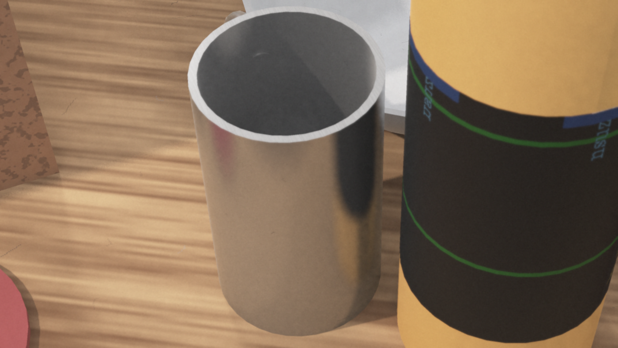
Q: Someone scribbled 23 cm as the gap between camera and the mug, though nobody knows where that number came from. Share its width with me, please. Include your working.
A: Distance from the camera ≈ 39.1 cm
Opposite edges: (201, 169), (382, 173)
Size in pixels = √((382 - 201)² + (173 - 169)²) = 181 px
Focal length ≈ 1120 px
Real size = distance from the camera · size in pixels / focal length = 39.1 · 181 / 1120 = 6.3 cm
